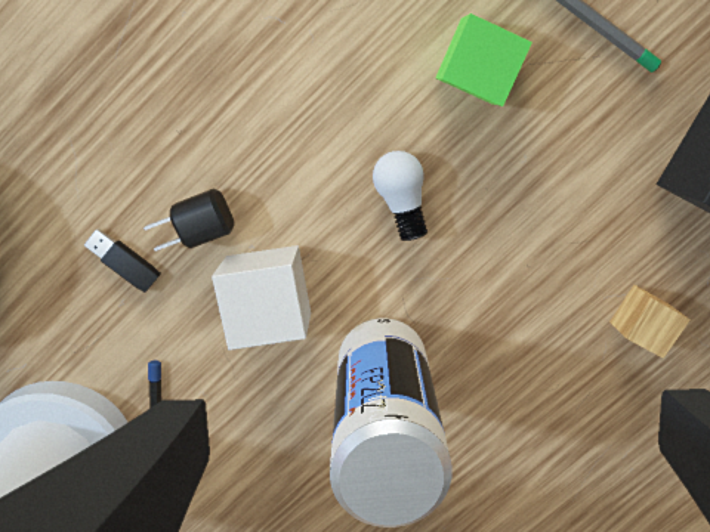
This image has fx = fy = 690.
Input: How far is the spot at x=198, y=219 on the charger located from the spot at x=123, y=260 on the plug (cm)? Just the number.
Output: 5.8
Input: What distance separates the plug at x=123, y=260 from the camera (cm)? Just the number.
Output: 40.2
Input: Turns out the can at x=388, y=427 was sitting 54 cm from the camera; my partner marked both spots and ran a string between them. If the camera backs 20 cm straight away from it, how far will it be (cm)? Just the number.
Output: 74
